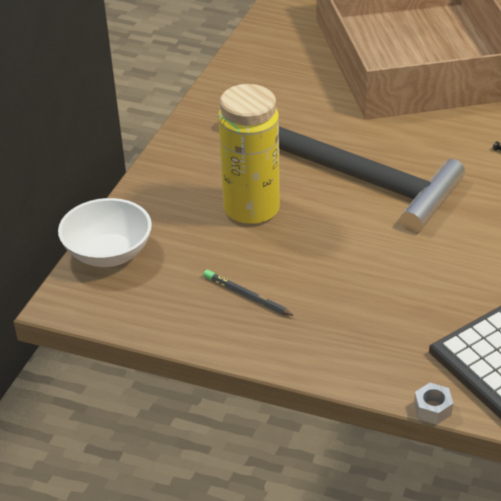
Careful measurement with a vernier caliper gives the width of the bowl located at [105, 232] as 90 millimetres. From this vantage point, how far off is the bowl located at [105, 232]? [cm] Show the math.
Real size ≈ 9.0 cm (as stated)
Edges: (58, 232), (149, 232)
Apparent size = 149 − 58 = 91 px
Focal length ≈ 1160 px
Depth = focal length × real size ÷ apparent size = 1160 × 9.0 ÷ 91 = 114.7 cm
